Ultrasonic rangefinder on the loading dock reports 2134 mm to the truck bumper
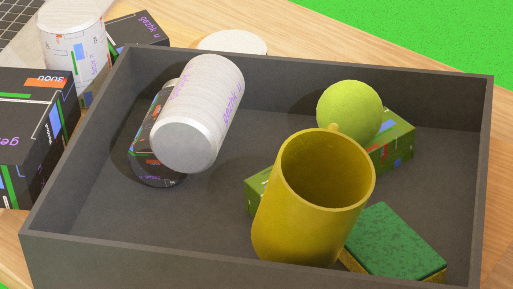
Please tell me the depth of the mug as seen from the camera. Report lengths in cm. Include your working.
True size: about 12.0 cm
Edge pixels: (291, 263), (340, 132)
Size in the image = sqrt((340 - 291)^2 + (263 - 132)^2) = 140 px
Focal length: about 970 px
Depth = focal length * true size / size in the image = 970 * 12.0 / 140 = 83.1 cm
